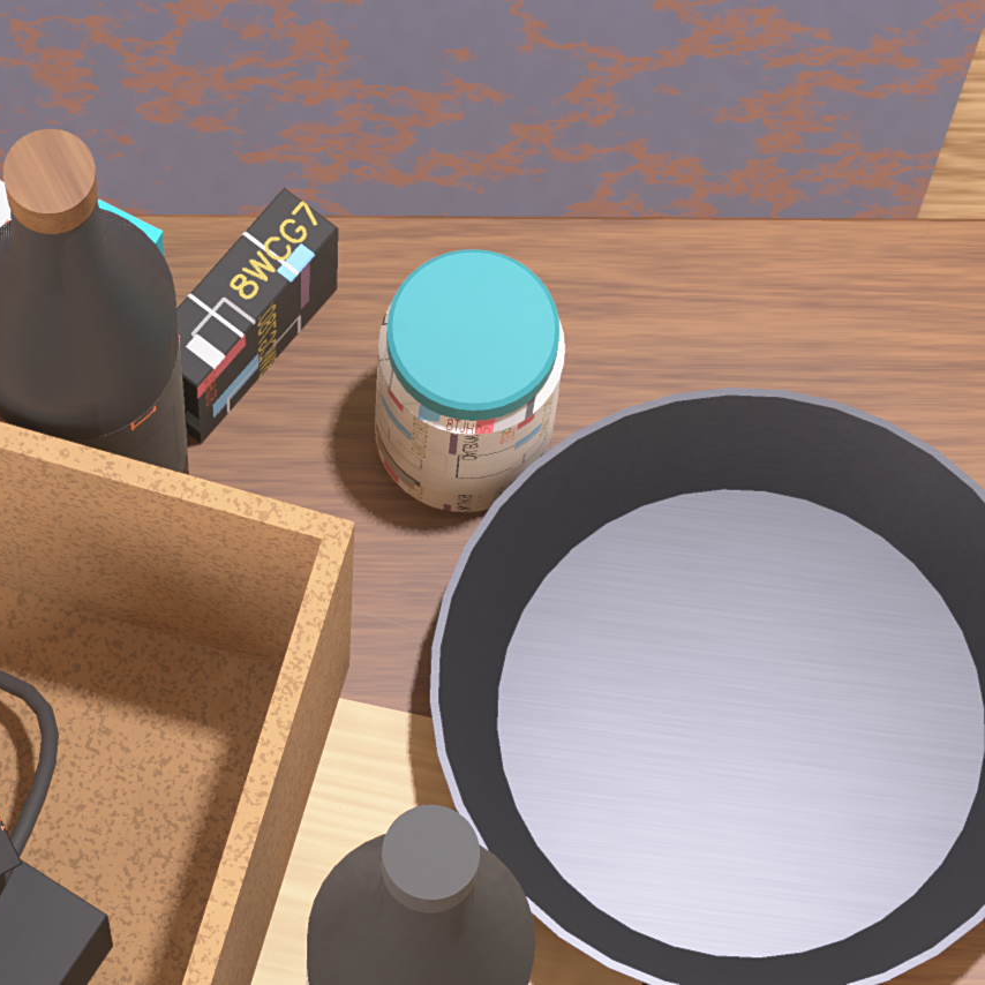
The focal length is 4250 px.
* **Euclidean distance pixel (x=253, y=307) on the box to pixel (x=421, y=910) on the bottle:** 0.4 m
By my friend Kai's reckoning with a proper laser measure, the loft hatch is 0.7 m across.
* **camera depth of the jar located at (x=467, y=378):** 1.6 m
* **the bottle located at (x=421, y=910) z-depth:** 1.3 m
